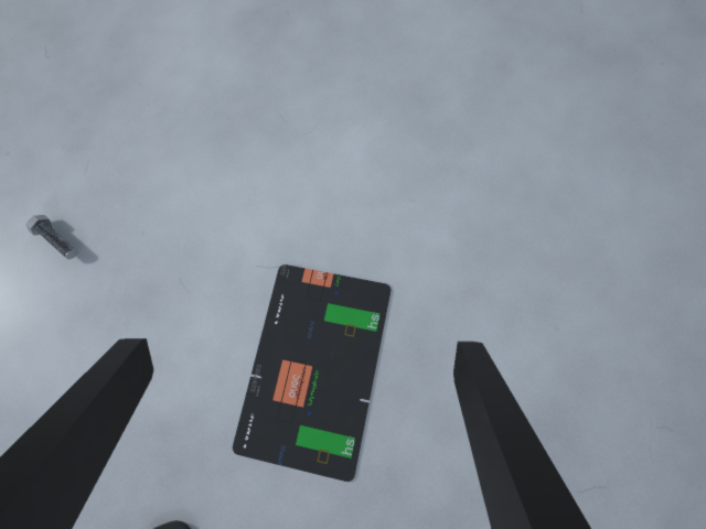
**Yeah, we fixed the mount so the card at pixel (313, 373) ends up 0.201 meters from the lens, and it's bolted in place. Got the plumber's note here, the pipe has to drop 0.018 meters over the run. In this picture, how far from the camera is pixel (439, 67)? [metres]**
0.237 meters.

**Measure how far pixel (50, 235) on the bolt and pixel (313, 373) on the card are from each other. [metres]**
0.145 meters.

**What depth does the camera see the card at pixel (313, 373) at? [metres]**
0.201 meters.

